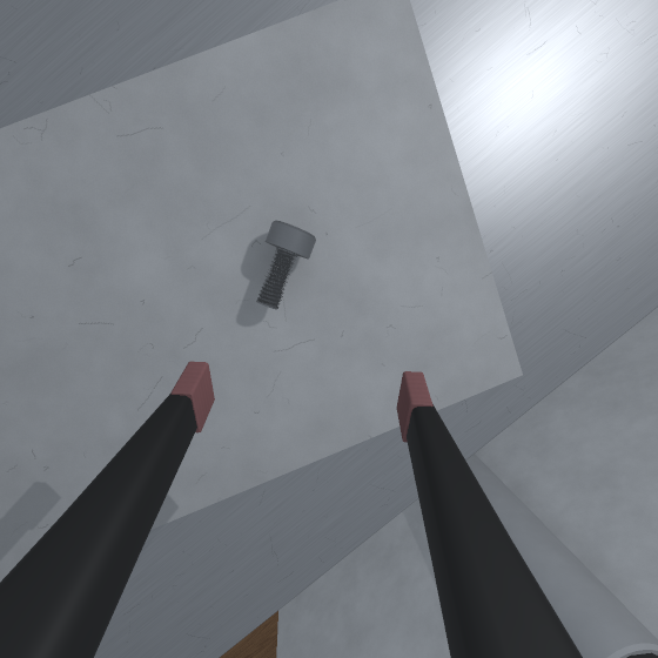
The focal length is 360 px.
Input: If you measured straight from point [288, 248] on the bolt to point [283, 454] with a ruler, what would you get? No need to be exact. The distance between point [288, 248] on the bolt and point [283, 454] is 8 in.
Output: 8 in
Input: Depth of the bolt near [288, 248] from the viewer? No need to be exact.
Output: 12 in
